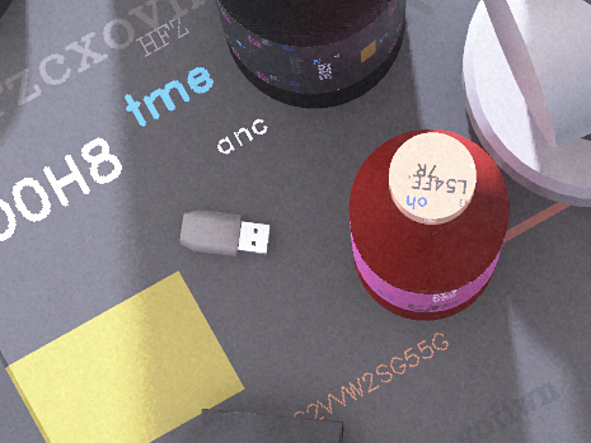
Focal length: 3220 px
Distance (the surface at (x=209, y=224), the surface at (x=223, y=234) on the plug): 0.7cm.
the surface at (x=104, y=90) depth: 134.8cm.
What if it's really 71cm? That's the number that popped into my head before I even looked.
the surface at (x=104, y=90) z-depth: 134.8cm.
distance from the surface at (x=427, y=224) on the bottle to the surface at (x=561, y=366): 22.5cm.
